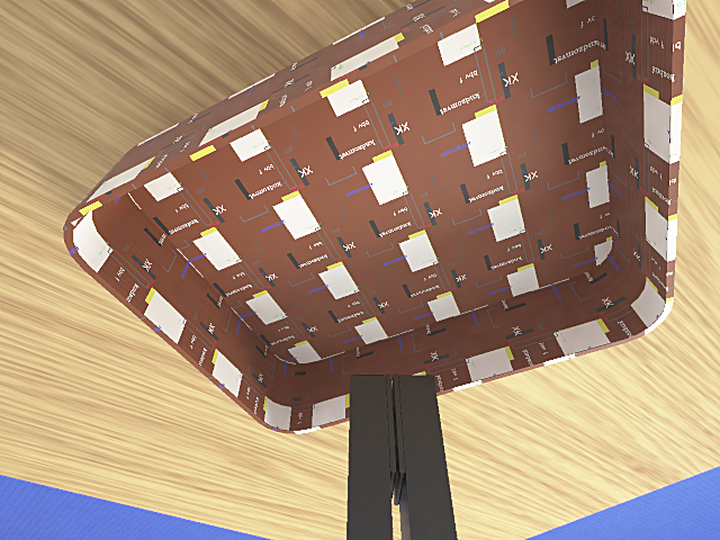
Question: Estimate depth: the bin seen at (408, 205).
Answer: About 22.4 cm

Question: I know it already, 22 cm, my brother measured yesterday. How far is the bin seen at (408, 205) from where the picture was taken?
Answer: 22 cm

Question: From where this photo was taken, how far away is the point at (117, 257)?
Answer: About 19 cm

